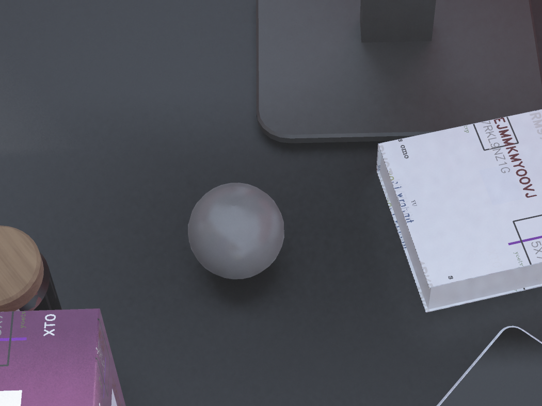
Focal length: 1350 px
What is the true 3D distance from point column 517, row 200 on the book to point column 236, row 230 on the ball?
200 mm
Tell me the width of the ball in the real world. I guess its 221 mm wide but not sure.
65 mm
